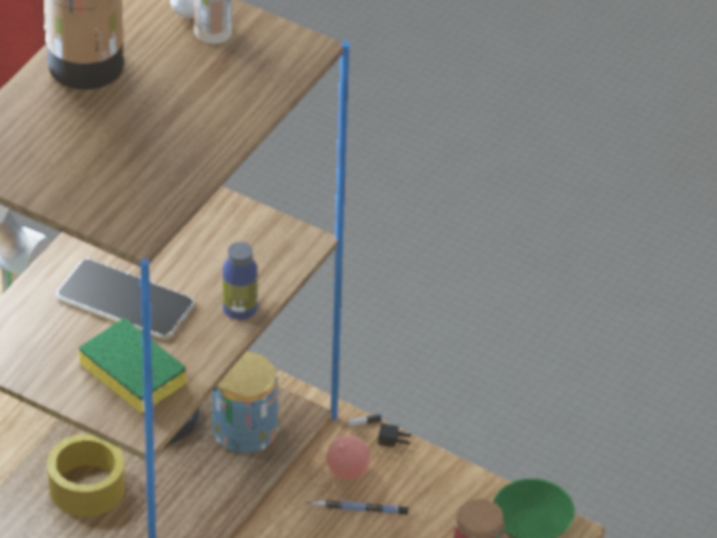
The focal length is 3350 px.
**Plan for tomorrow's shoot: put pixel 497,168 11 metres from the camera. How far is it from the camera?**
Around 5.94 metres.

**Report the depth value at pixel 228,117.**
Around 3.81 metres.

